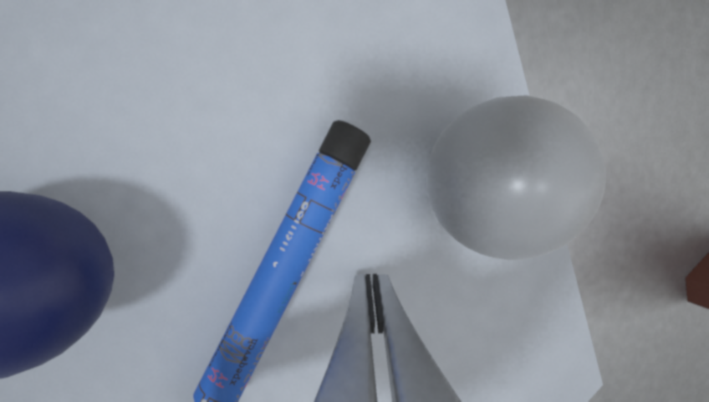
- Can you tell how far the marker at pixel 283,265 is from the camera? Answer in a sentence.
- It's about 113 millimetres away.
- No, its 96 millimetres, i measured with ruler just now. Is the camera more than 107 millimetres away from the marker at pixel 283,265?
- Nope
